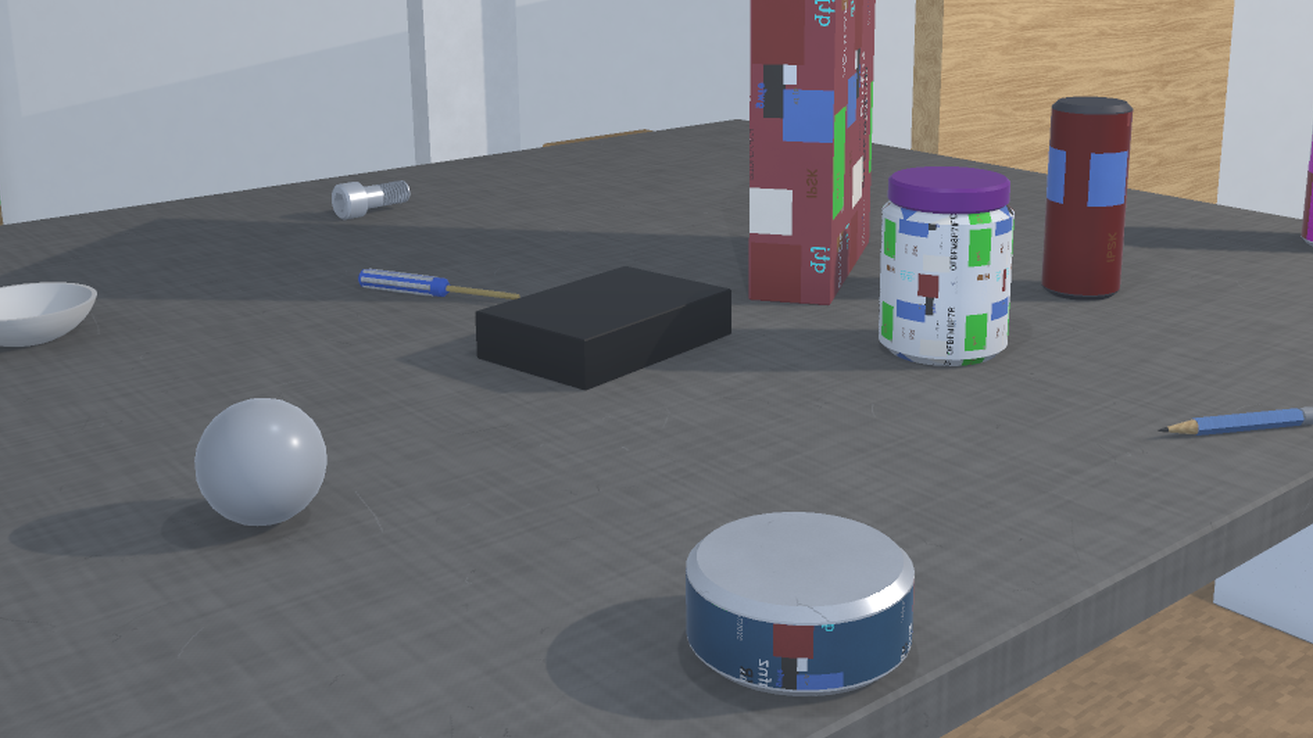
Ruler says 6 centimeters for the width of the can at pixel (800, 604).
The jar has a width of 6 centimeters.
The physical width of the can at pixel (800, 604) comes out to 6 centimeters.
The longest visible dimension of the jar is 9 centimeters.
